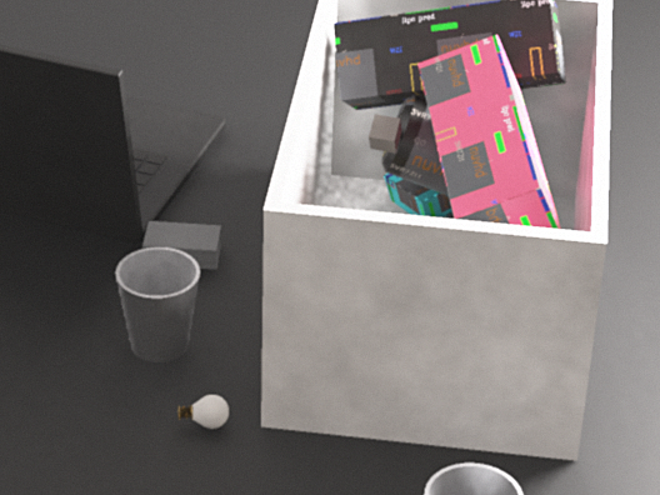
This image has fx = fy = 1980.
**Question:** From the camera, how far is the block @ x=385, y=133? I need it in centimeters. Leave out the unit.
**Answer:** 168

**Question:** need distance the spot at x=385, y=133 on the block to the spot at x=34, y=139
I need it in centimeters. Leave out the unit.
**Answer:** 33

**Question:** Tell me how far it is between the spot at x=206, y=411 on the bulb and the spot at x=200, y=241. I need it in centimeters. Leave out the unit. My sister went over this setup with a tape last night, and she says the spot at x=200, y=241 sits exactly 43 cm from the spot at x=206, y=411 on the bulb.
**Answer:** 43

